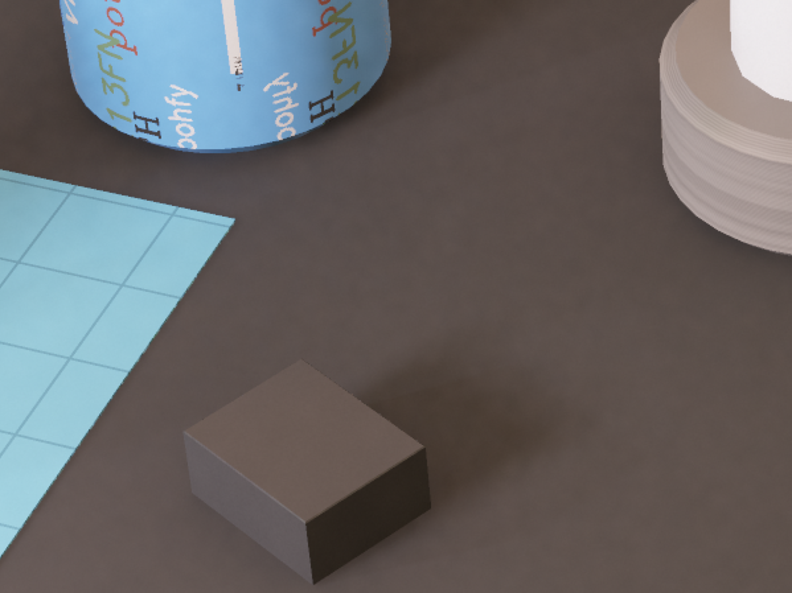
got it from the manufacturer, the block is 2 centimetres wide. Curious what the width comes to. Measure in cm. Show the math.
True size = 2.0 cm, as given
Answer: 2.0 cm
